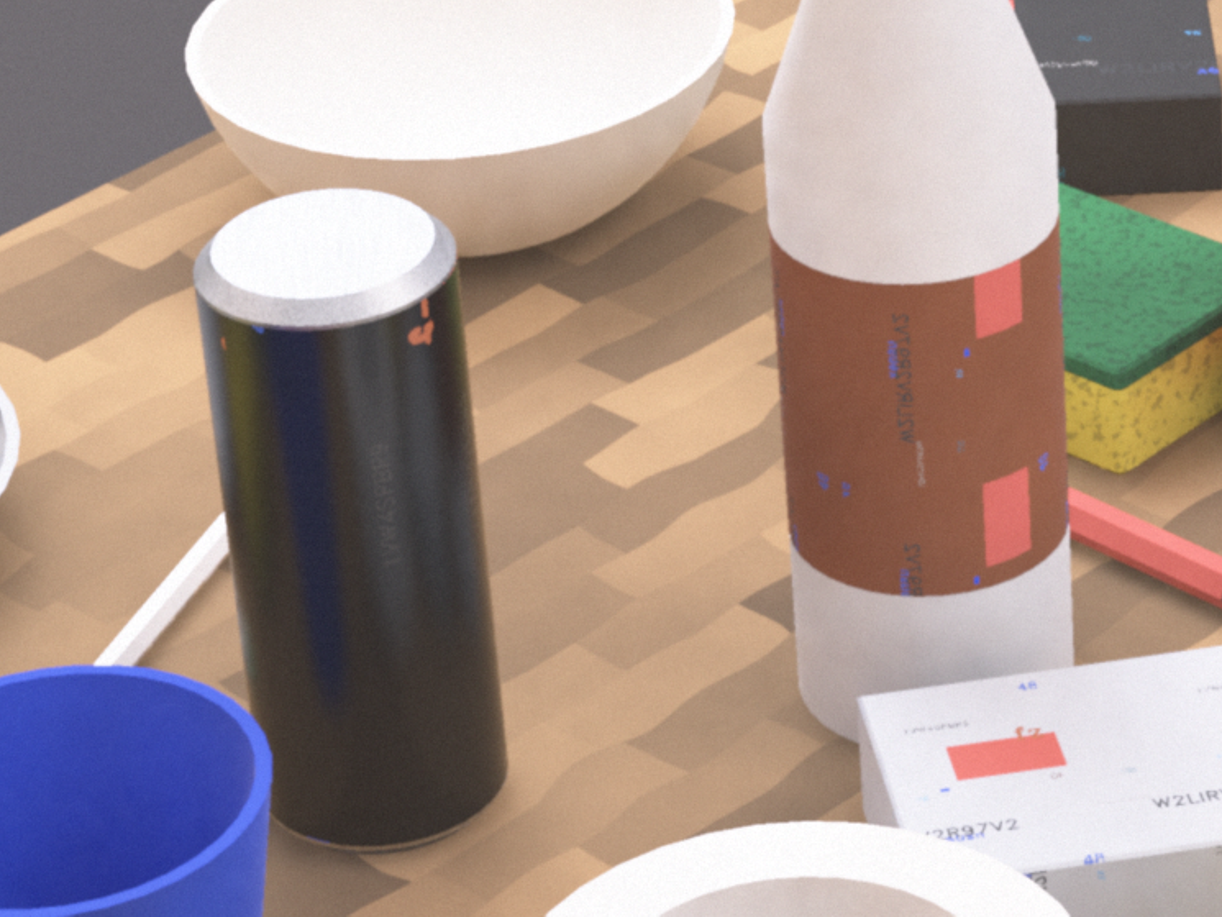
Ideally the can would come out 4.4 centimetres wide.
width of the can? Roughly 5.2 centimetres.
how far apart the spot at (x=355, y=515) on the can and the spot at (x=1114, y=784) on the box Roughly 16.1 centimetres in a straight line.
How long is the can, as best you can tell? My estimate is 14 centimetres.
